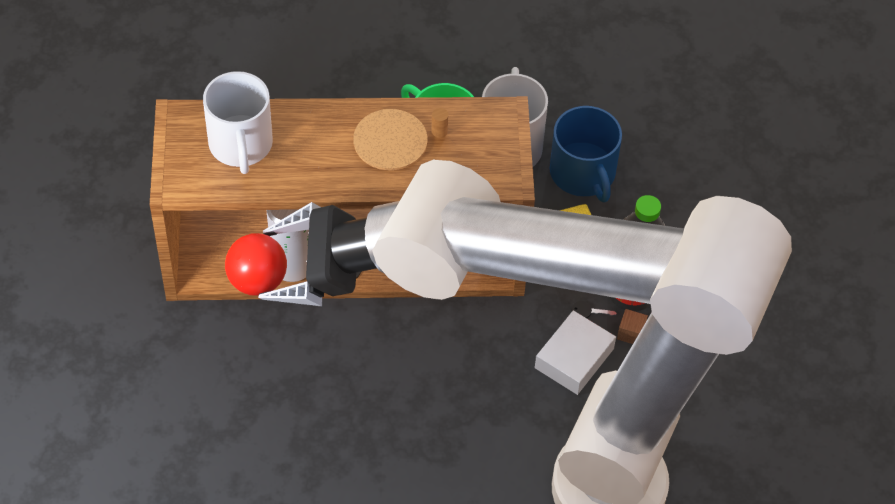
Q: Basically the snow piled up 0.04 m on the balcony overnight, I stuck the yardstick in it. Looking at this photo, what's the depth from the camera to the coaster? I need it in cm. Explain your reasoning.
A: Physical span: about 8.8 cm
Opposite edges: (353, 139), (427, 139)
Span in the image = 427 - 353 = 74 px
Focal length: about 1980 px
Distance from the camera = focal length * physical span / span in the image = 1980 * 8.8 / 74 = 235.5 cm
